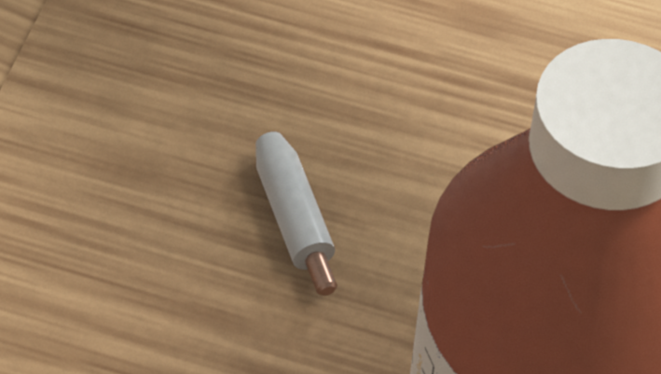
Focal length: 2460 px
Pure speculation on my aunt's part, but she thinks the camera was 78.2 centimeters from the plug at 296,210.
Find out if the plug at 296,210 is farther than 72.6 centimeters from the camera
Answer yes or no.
no
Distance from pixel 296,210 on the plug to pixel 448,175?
about 4.6 centimeters
